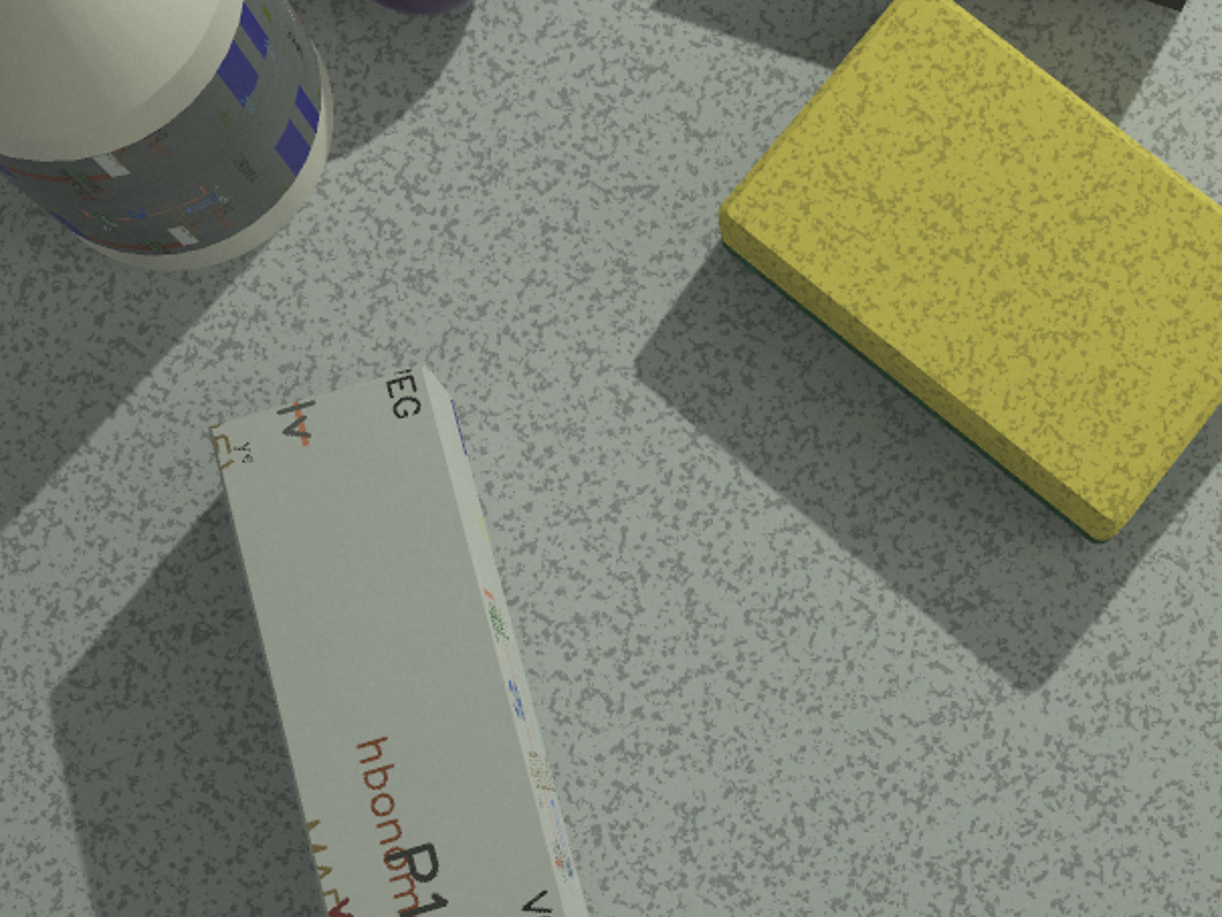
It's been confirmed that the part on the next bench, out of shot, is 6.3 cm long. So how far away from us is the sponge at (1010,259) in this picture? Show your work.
Physical size ≈ 10.1 cm
Edges: (812, 98), (1209, 415)
Size in pixels = sqrt((1209 - 812)^2 + (415 - 98)^2) = 508 px
Focal length ≈ 2610 px
Distance from the camera = focal length * physical size / size in pixels = 2610 * 10.1 / 508 = 51.9 cm
